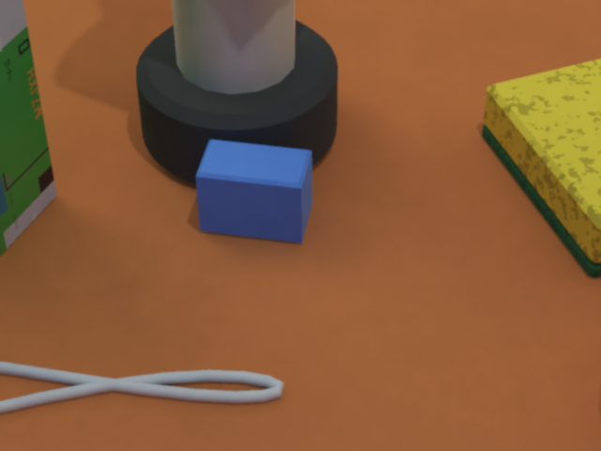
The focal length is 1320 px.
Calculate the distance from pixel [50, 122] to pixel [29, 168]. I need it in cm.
6
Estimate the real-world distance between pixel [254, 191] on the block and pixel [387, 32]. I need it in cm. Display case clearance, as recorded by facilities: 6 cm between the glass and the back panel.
14.1
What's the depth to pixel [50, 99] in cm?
53
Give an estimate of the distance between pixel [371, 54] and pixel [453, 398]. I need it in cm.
18.7
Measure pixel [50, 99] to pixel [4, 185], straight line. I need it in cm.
8.7
